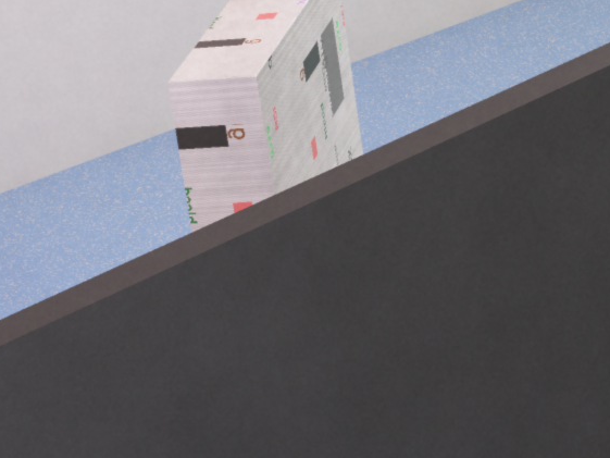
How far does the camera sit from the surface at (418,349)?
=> ~1.42 metres
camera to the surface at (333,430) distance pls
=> ~1.4 metres
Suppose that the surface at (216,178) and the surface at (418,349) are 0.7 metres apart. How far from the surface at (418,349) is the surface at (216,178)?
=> 0.7 metres
